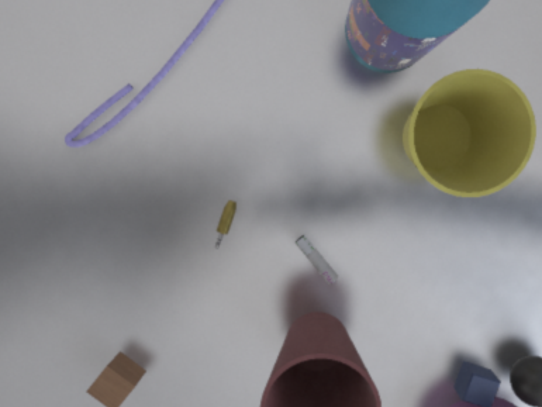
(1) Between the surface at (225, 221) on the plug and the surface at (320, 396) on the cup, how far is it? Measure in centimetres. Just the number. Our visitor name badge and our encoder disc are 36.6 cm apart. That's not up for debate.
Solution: 15.2
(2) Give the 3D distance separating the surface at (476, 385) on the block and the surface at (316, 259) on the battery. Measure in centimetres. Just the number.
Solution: 16.1
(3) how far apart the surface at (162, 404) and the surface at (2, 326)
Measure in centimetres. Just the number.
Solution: 14.9
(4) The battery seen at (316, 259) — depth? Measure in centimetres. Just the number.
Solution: 38.9
